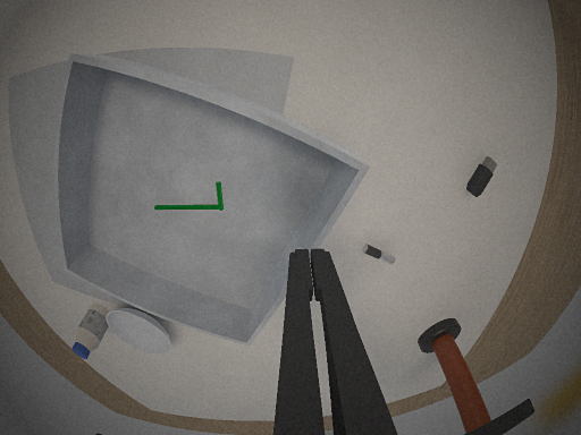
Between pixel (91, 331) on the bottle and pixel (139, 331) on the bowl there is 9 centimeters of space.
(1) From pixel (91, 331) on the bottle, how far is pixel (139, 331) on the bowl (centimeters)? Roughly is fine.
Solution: 9 centimeters.
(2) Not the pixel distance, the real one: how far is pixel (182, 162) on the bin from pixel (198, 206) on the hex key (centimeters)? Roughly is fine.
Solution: 5 centimeters.
